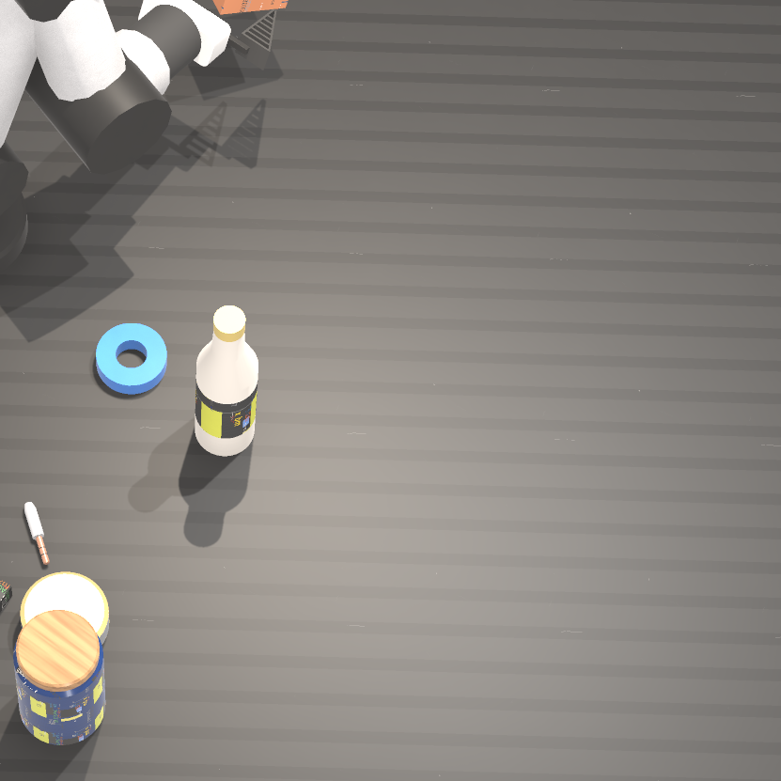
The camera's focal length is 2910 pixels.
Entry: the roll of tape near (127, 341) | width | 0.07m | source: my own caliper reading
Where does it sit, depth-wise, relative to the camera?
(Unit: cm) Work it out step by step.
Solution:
Actual span = 7.0 cm (given)
Edge pixels: (96, 358), (165, 358)
Span in pixels = 165 - 96 = 69 px
Distance from the camera = focal length * actual span / span in pixels = 2910 * 7.0 / 69 = 295.2 cm
